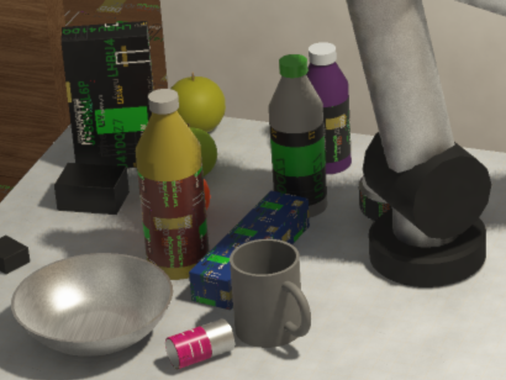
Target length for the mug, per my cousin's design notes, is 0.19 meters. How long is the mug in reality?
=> Around 0.11 meters.
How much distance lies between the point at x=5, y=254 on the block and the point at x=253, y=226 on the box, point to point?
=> Around 0.26 meters.
